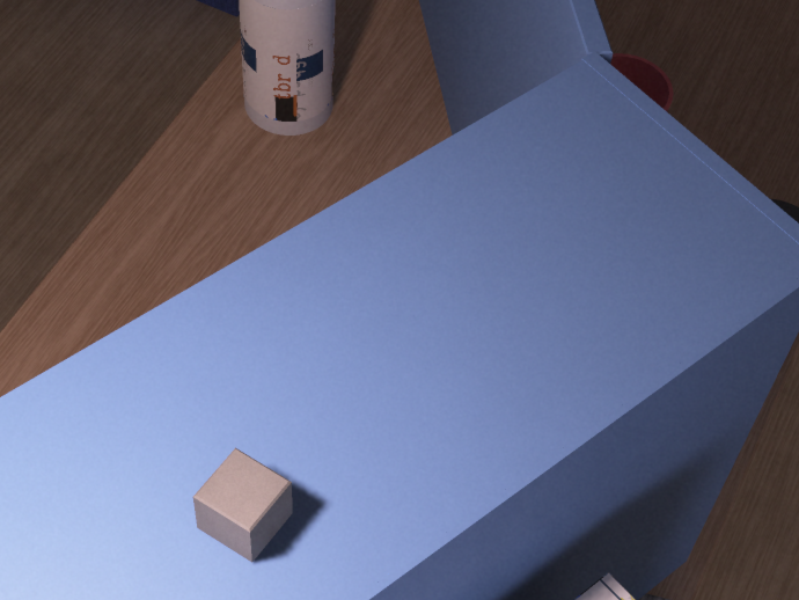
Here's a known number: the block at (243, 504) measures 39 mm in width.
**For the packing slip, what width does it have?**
39 mm

